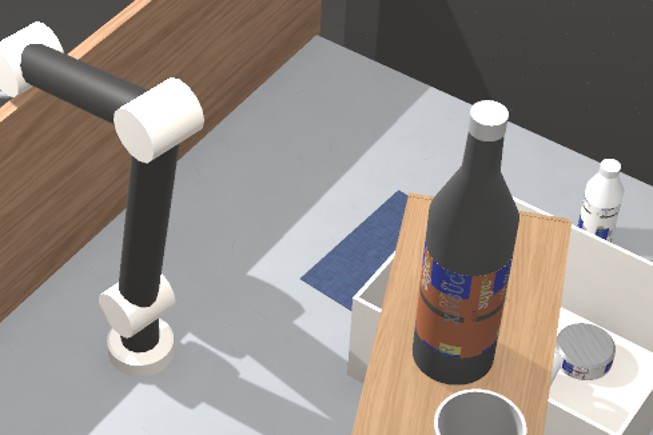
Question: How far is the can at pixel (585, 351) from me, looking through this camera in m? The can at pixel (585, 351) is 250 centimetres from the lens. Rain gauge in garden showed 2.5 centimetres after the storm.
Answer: 2.5 metres.

